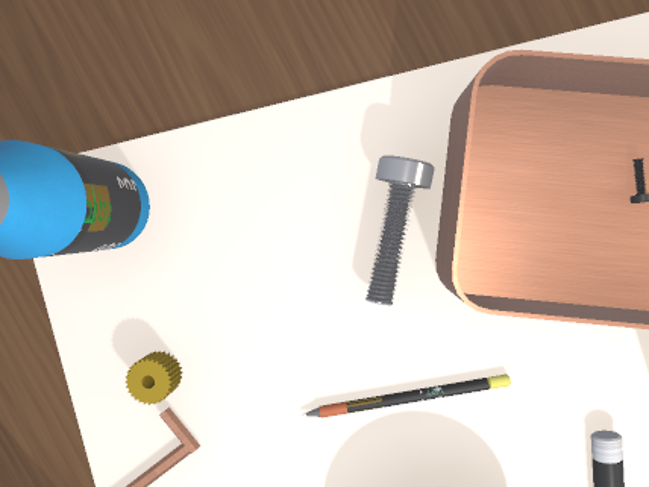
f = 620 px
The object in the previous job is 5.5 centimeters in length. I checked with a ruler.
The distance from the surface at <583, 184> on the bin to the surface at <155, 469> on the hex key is 29.7 centimeters.
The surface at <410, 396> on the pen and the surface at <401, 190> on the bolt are 11.8 centimeters apart.
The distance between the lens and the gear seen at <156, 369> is 34.7 centimeters.
